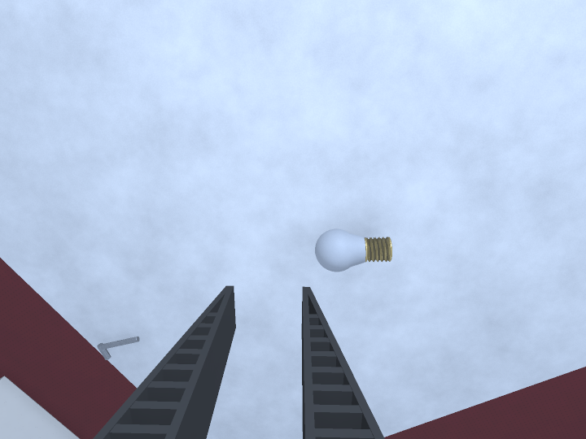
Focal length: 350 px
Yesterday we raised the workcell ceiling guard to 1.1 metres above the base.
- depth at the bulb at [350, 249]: 0.341 metres
